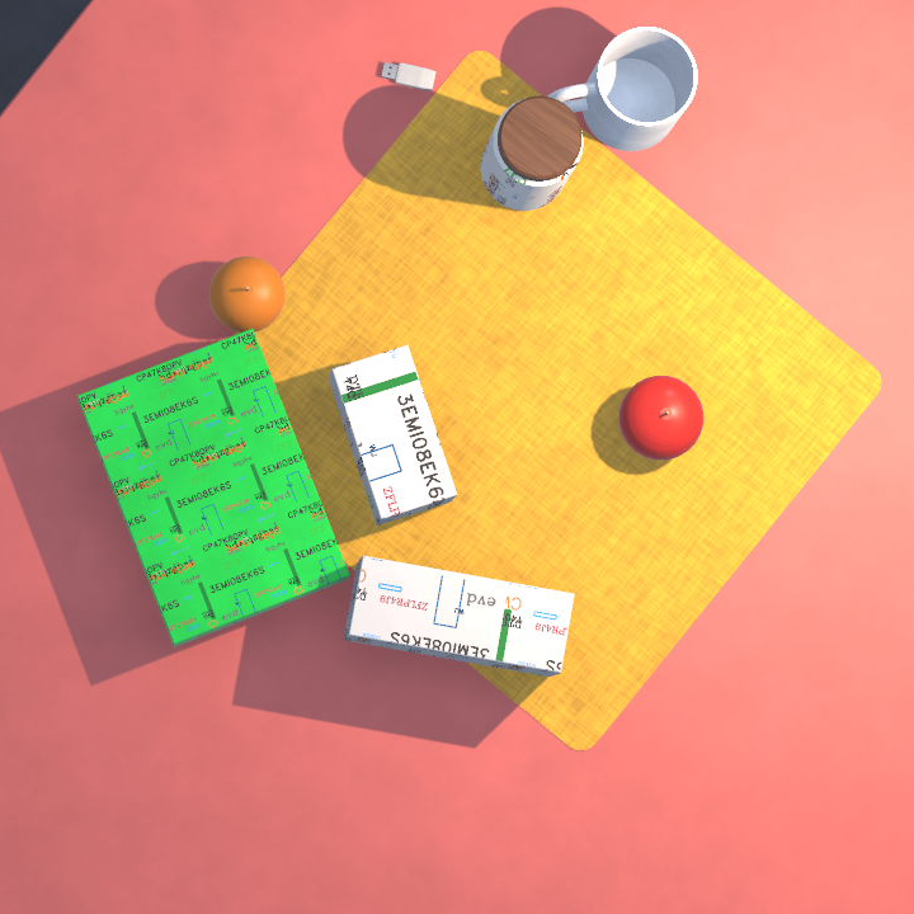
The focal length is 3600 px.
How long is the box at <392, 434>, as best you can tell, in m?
Approx. 0.13 m
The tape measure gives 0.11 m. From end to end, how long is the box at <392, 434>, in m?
0.11 m
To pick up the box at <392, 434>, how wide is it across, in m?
Approx. 0.06 m
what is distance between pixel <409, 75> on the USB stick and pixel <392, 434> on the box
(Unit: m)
Approx. 0.26 m
